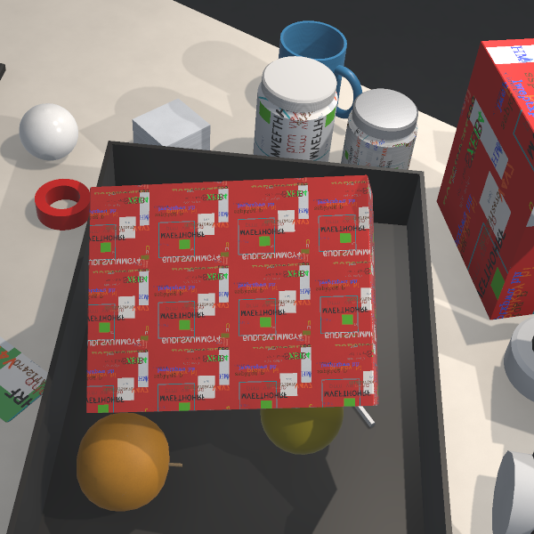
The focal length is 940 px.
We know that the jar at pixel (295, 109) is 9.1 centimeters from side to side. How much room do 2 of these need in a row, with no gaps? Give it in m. That comes to 0.182 meters.
